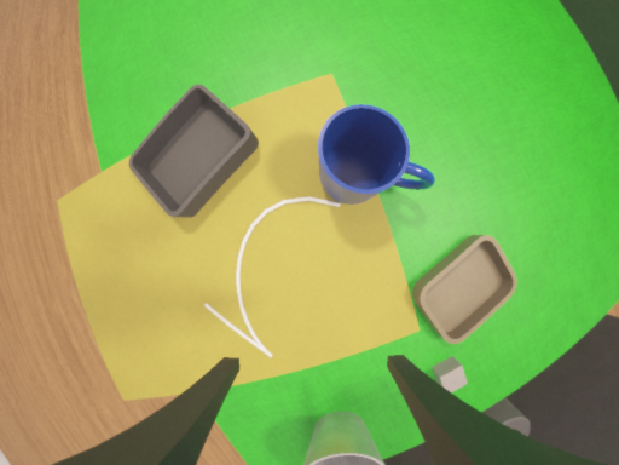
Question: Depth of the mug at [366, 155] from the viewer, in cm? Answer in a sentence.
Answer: That's 30.4 cm.

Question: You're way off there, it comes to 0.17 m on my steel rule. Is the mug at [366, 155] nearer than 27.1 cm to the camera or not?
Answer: yes

